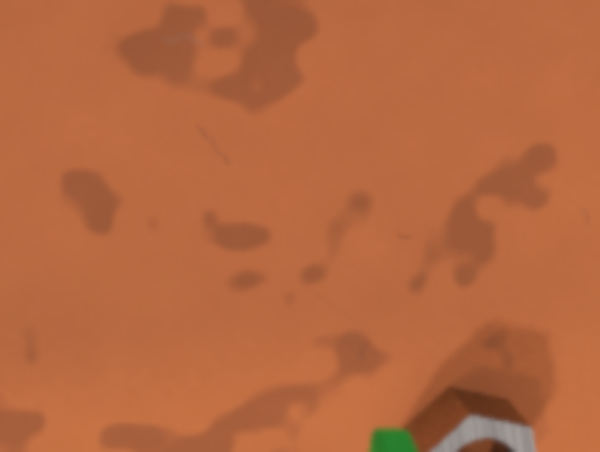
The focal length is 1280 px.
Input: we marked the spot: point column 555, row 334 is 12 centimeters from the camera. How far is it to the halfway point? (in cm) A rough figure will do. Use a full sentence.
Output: Going by the figure you gave, it's 6 centimeters.
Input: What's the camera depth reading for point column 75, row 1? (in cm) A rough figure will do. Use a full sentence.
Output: Along the camera's viewing axis, point column 75, row 1 is 10 centimeters out.
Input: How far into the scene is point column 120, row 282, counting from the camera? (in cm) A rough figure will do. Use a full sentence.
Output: Point column 120, row 282 has a depth from the camera of 11 centimeters.
